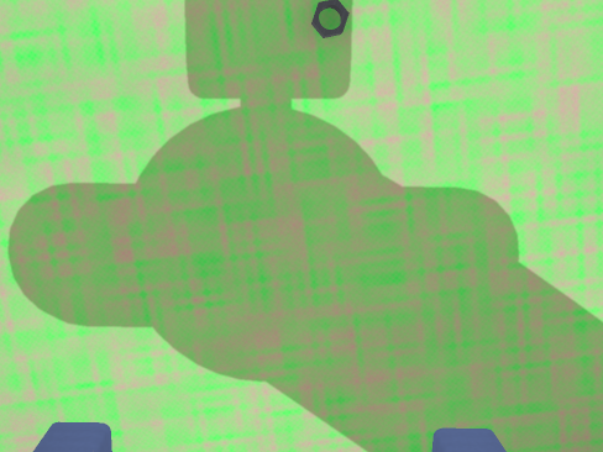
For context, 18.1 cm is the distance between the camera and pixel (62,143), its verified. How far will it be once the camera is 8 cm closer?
10.1 cm.
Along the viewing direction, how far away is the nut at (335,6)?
17.5 cm.
